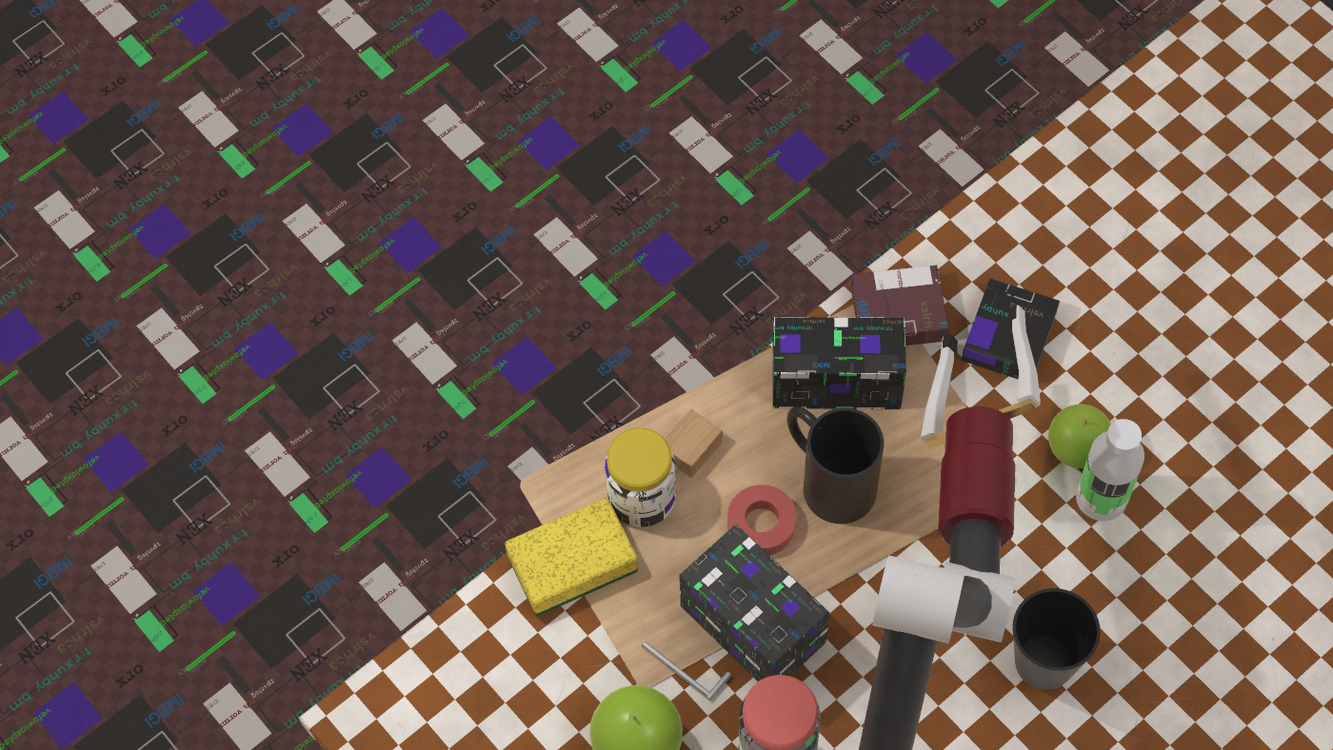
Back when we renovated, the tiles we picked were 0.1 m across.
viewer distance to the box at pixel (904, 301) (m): 2.3
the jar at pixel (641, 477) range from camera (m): 2.2
